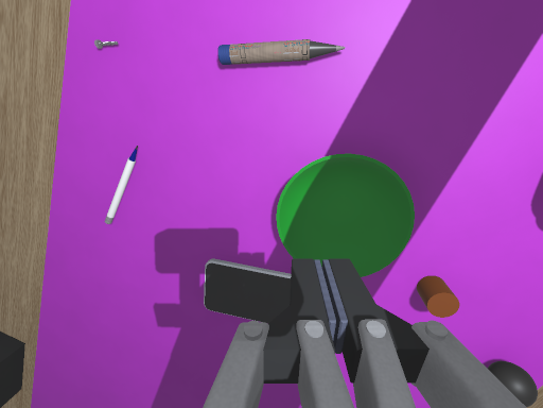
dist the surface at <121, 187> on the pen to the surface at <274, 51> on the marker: 0.218 meters
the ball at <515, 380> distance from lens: 0.257 meters
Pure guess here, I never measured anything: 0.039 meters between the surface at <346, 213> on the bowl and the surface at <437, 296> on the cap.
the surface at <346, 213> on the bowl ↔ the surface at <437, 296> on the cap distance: 0.114 meters
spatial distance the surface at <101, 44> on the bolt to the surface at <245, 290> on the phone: 0.295 meters
